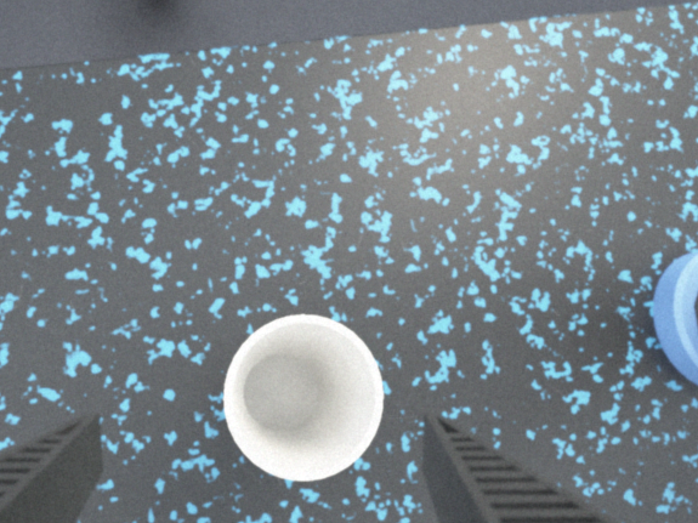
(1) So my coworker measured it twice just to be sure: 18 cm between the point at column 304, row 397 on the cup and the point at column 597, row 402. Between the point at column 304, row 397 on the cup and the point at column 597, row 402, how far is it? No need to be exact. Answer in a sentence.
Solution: It's 18 cm, as stated.
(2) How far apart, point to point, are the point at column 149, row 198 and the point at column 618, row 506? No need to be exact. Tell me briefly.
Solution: 32 cm
